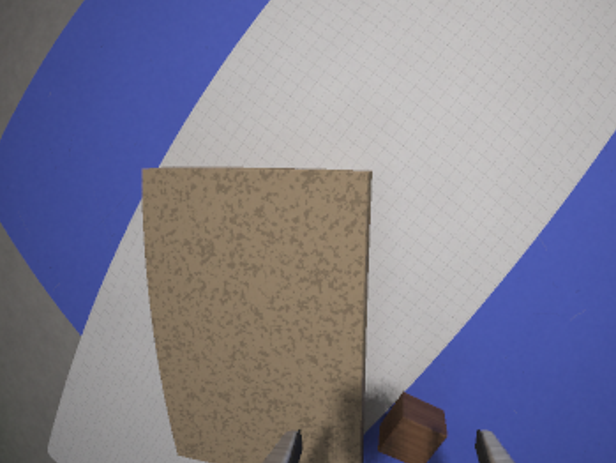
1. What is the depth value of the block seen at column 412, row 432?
I'd say 10.1 inches.
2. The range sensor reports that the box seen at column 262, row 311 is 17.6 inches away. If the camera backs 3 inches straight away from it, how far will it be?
That comes to 20.6 inches.
